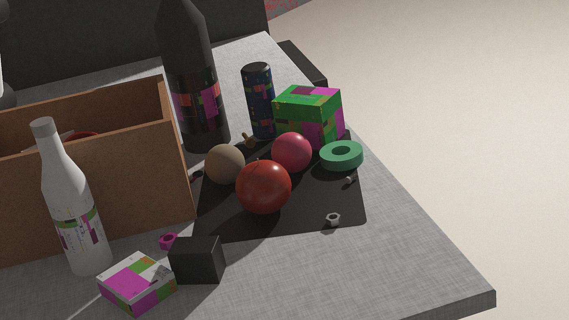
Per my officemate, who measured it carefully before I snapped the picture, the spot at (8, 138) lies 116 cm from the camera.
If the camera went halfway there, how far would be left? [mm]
580 mm.
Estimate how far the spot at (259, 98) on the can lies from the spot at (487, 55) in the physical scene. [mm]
Around 2563 mm.
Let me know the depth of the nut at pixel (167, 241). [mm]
Around 1040 mm.
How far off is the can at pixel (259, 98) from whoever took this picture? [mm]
Around 1240 mm.
